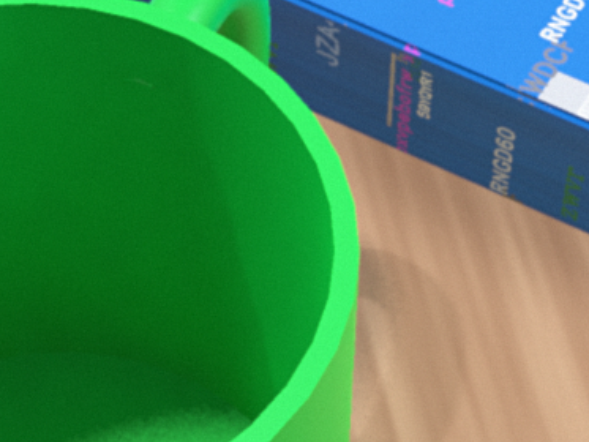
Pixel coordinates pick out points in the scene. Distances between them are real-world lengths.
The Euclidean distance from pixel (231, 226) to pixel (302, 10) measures 0.07 metres.
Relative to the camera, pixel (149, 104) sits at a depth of 0.33 metres.
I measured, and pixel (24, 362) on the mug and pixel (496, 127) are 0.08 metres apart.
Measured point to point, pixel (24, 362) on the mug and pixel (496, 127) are 0.08 metres apart.
